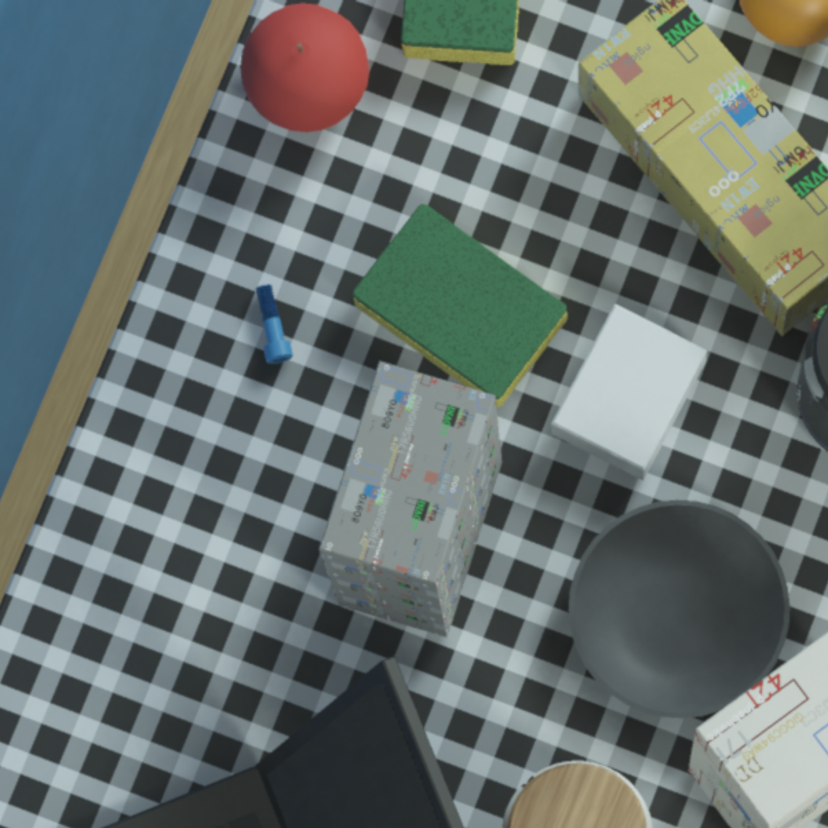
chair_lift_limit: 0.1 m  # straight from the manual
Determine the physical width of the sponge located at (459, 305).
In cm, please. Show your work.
Distance ≈ 235.2 cm
Edges: (423, 355), (496, 255)
Size in pixels = sqrt((496 - 423)^2 + (355 - 255)^2) = 124 px
Focal length ≈ 4180 px
Physical size = distance * size in pixels / focal length = 235.2 * 124 / 4180 = 7.0 cm
